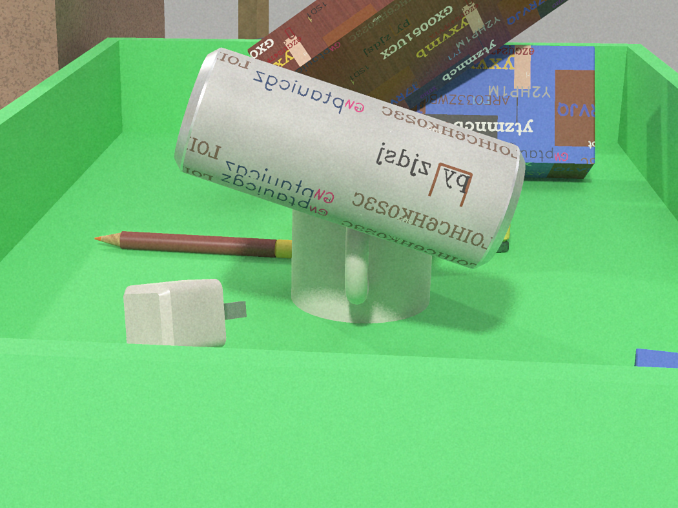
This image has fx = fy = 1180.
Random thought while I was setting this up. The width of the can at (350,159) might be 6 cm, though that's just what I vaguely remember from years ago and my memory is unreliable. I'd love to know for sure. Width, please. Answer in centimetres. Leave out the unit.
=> 5.1
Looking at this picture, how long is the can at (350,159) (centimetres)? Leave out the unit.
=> 13.3
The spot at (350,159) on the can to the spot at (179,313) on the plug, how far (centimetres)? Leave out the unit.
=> 9.1
